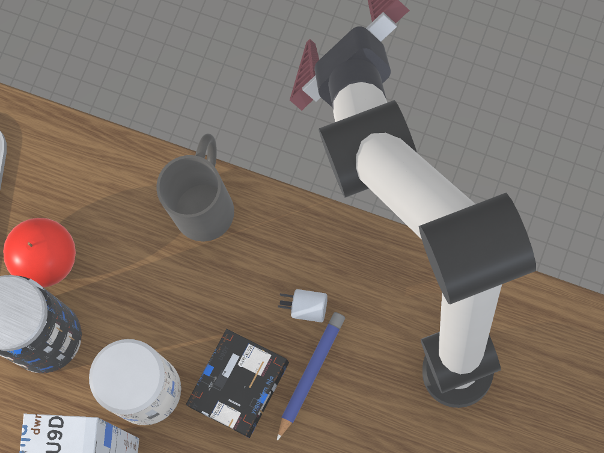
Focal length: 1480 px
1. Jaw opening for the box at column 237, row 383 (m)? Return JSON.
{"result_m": 0.07}
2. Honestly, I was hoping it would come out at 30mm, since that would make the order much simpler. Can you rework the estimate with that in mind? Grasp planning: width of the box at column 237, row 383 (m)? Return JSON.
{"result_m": 0.07}
